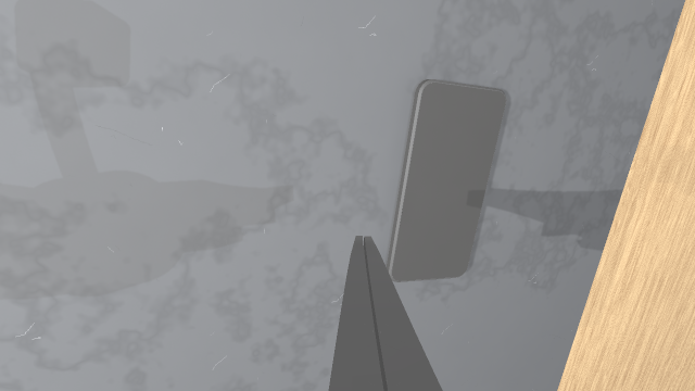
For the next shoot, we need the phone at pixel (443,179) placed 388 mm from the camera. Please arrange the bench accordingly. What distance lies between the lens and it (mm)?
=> 280 mm
